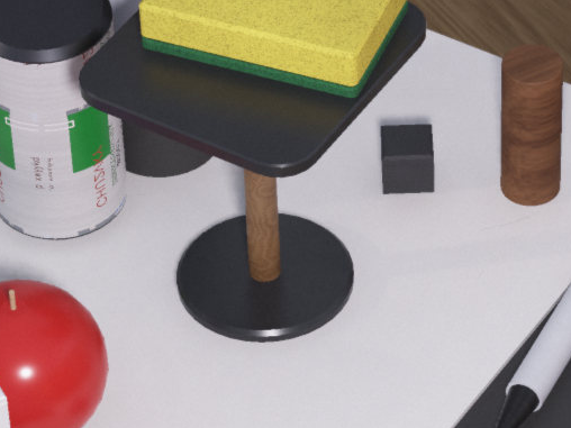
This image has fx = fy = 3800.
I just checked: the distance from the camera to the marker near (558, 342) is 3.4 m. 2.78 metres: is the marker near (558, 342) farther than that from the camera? Yes.
